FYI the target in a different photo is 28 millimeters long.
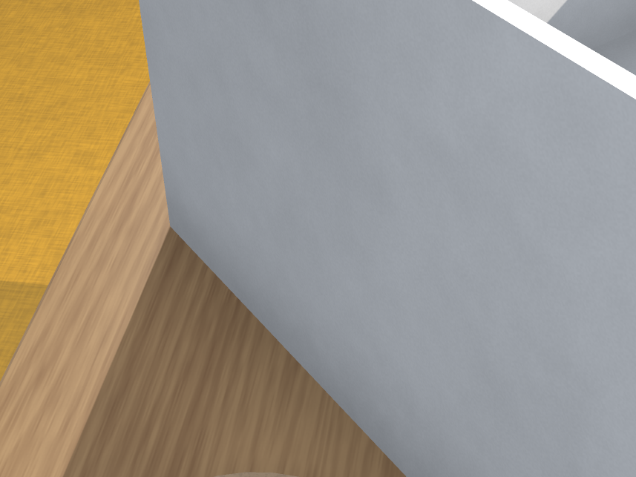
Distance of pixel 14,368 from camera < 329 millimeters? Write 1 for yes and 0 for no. 0
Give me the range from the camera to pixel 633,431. 251 millimeters
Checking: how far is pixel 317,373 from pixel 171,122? 101 millimeters
